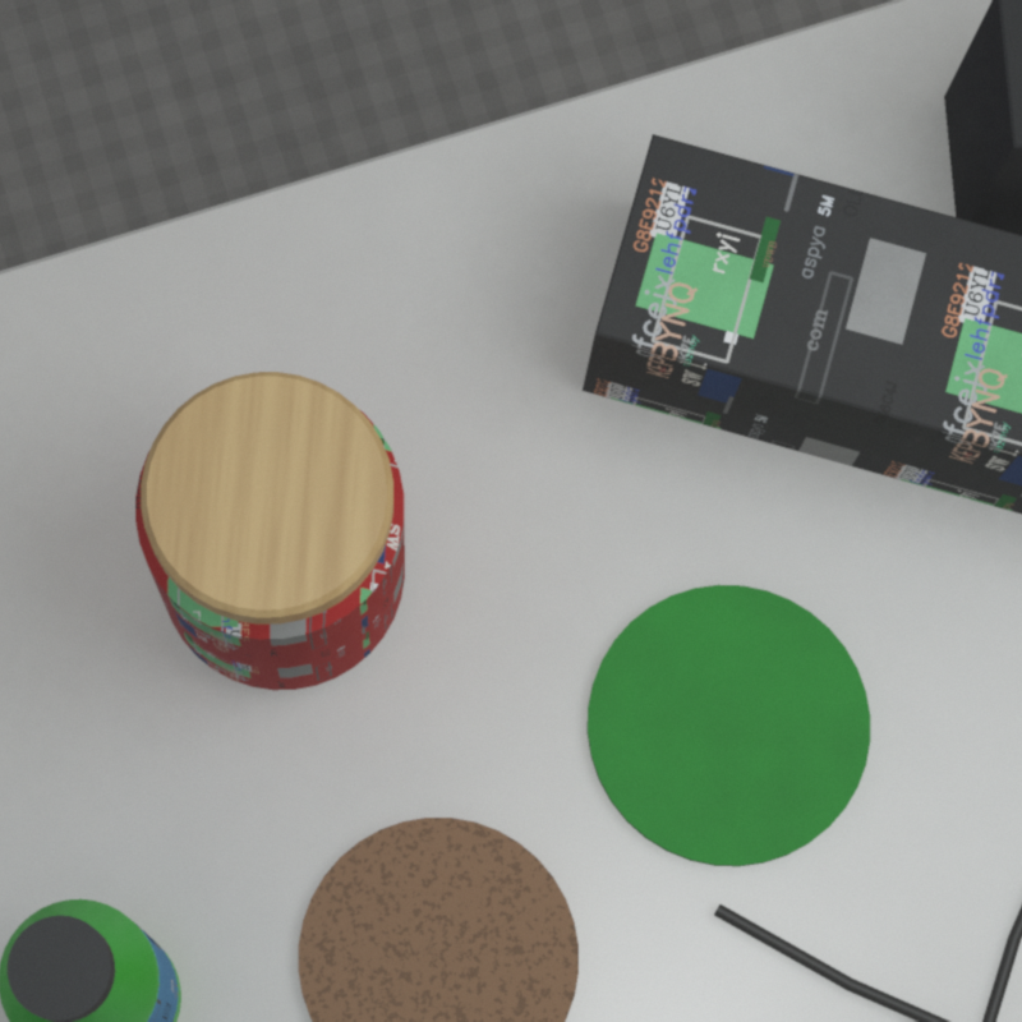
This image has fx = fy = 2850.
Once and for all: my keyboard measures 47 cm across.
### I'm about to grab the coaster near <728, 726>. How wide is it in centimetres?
In reality, the coaster near <728, 726> is 9.8 cm wide.

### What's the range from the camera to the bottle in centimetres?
The camera is separated from the bottle by 82.4 cm.

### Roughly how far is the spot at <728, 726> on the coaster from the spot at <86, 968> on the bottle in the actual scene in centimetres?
The straight-line distance between the spot at <728, 726> on the coaster and the spot at <86, 968> on the bottle is 26.7 cm.

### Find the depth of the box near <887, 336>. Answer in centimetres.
The range from the camera to the box near <887, 336> is 94.7 cm.

